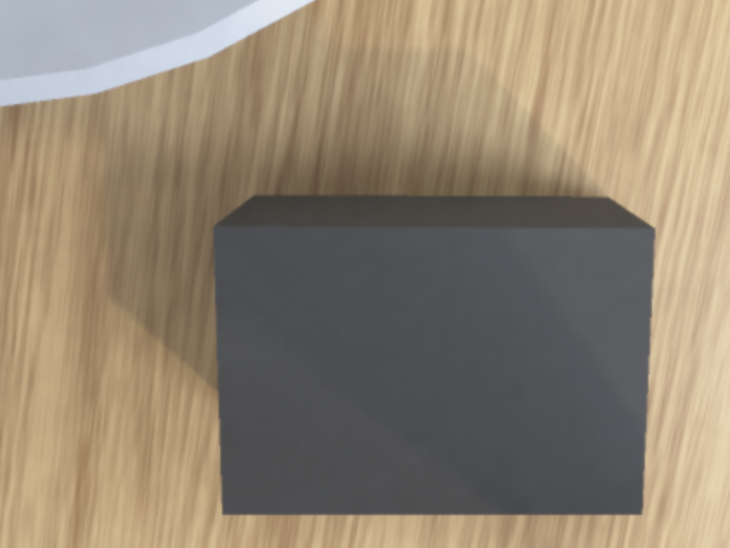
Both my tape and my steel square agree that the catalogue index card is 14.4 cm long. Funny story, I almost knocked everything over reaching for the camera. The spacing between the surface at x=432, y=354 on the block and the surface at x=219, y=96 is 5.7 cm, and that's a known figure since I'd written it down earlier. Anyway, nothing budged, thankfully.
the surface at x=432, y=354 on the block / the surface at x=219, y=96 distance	5.7 cm.
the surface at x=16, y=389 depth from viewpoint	16.9 cm.
